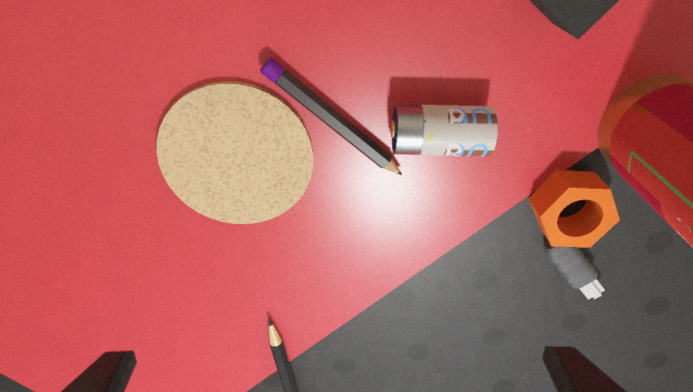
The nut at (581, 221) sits 307 mm from the camera.
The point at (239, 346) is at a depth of 368 mm.
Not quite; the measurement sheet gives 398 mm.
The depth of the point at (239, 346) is 398 mm.
